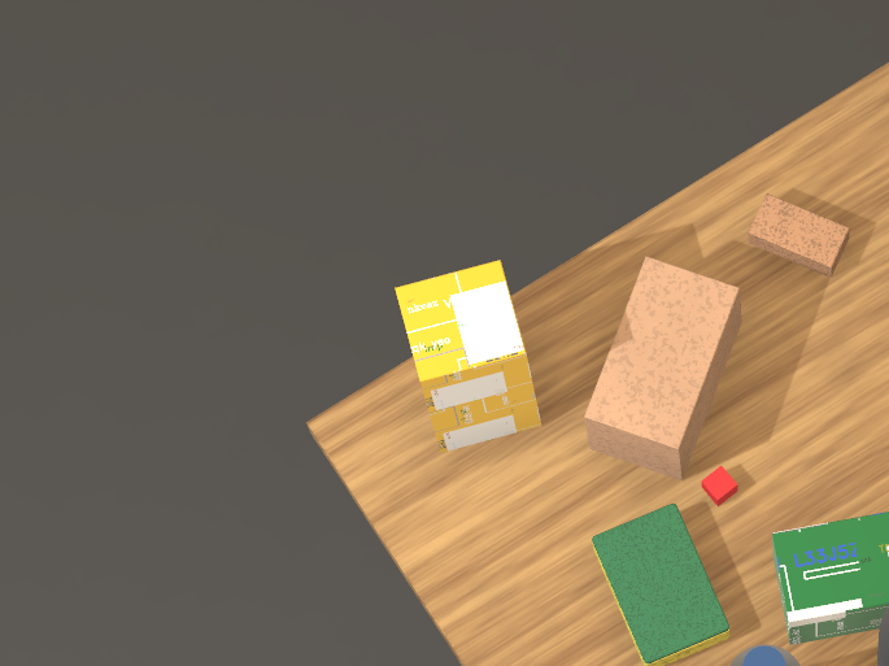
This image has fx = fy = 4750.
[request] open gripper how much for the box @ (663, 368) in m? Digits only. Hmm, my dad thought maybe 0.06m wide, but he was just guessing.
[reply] 0.08
